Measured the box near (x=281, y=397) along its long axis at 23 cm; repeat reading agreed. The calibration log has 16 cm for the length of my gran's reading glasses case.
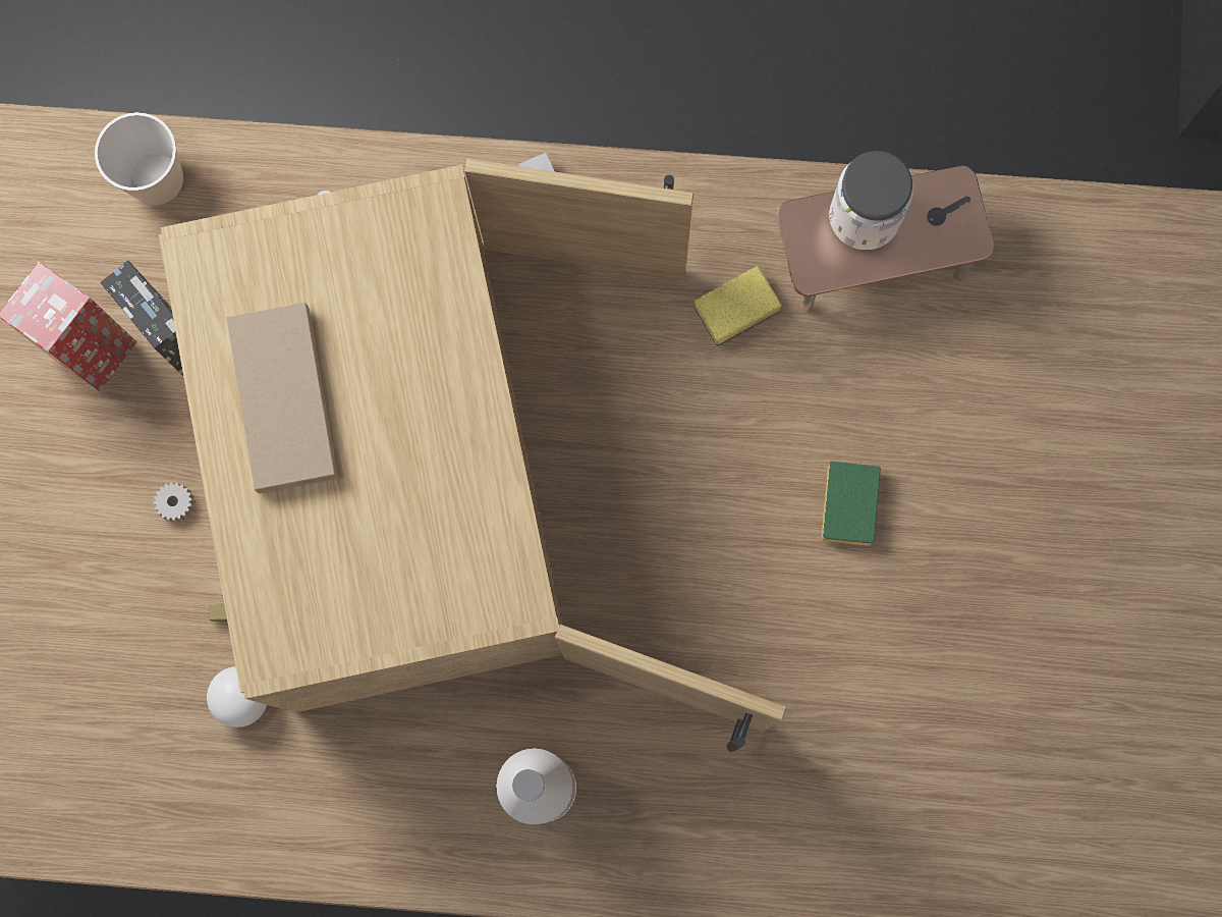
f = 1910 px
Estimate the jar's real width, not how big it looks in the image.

about 10 cm

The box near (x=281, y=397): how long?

23 cm

